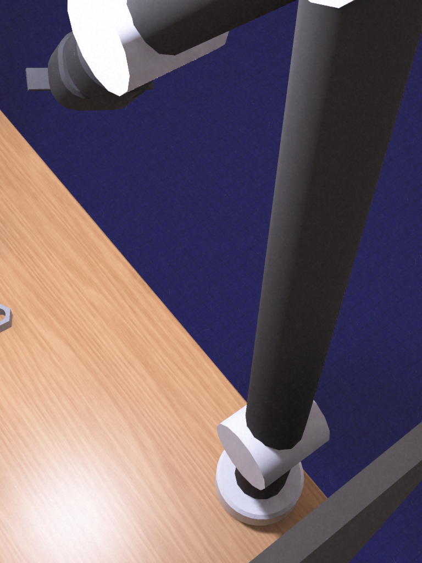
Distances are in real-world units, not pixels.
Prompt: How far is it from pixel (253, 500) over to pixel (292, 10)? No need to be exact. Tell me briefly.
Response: About 232 centimeters.

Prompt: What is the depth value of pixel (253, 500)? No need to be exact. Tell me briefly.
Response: Roughly 88 centimeters.

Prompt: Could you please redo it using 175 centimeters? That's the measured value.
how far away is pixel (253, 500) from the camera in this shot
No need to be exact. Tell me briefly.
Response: 175 centimeters, as you mentioned.

